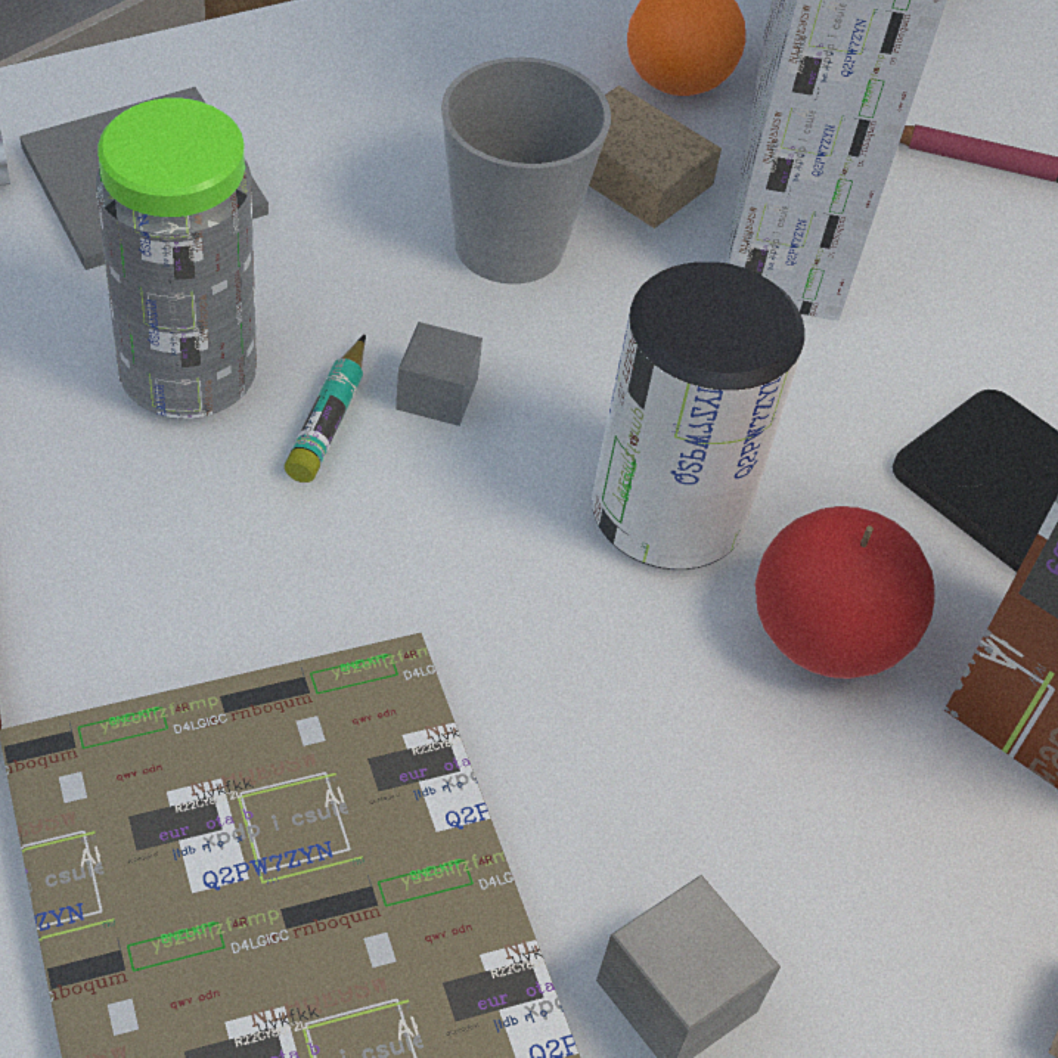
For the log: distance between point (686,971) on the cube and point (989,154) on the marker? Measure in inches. Approximately 19.5 inches
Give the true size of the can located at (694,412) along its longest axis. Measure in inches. Approximately 5.1 inches
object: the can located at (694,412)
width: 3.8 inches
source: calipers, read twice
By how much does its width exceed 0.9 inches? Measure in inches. 2.9 inches
